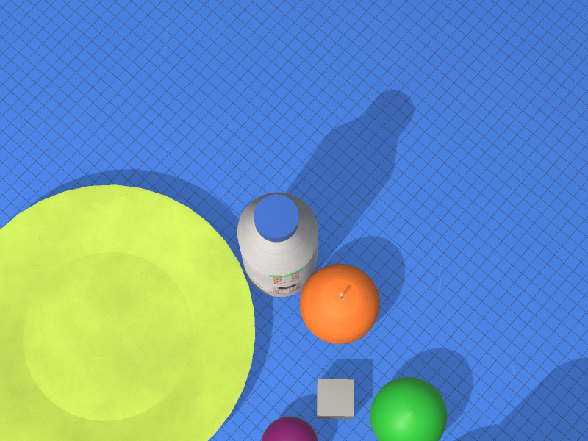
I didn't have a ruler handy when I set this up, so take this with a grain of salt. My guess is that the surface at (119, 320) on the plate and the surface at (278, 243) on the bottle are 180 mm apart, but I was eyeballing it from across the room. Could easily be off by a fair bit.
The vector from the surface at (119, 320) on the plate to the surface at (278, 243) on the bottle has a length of 181 mm.
